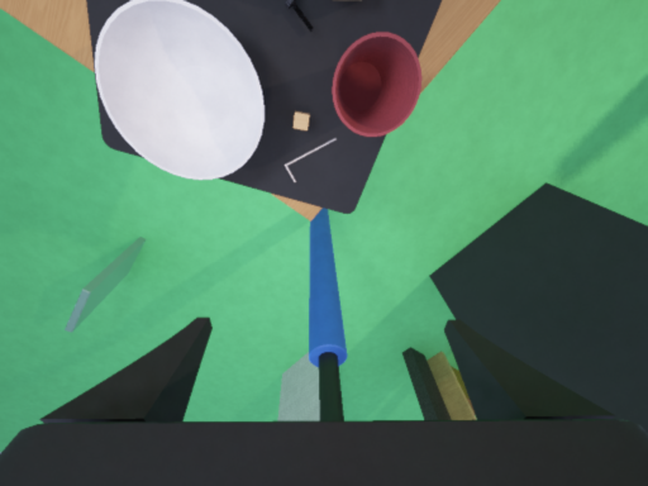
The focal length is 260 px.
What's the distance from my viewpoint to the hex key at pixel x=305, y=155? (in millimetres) 373 mm.
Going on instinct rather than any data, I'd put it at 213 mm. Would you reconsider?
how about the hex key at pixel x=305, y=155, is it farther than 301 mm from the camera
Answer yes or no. Yes.
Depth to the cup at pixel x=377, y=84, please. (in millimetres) 329 mm.
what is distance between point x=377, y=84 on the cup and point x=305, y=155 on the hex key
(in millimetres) 129 mm.
